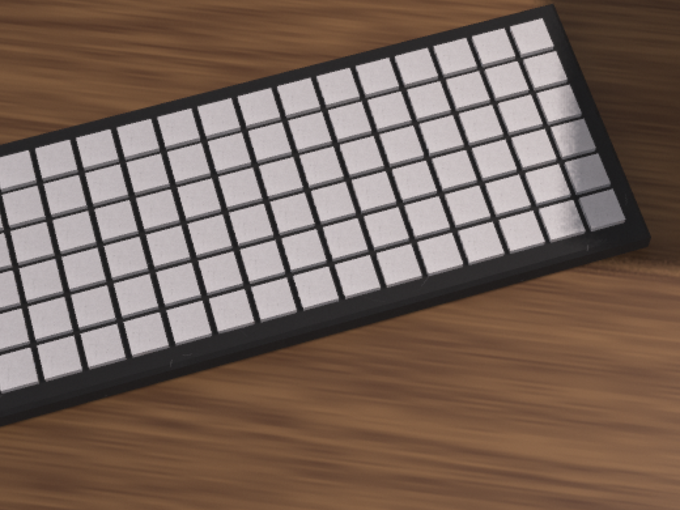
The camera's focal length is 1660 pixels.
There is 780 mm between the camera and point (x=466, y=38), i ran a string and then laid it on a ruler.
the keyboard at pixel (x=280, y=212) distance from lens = 742 mm.
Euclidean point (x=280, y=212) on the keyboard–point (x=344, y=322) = 59 mm.
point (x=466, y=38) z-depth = 780 mm.
